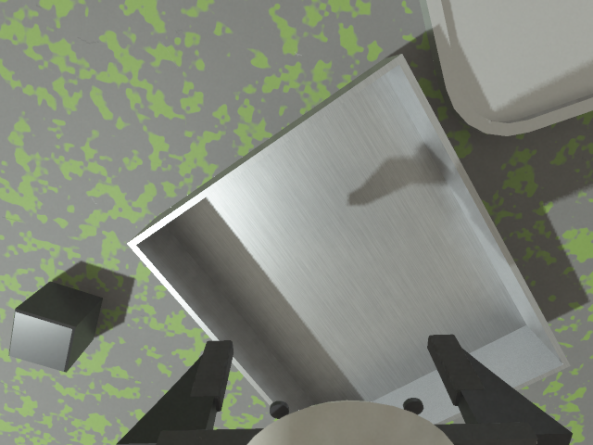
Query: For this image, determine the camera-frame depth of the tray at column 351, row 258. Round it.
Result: 23 cm
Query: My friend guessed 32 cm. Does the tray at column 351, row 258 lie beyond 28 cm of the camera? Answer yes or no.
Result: no
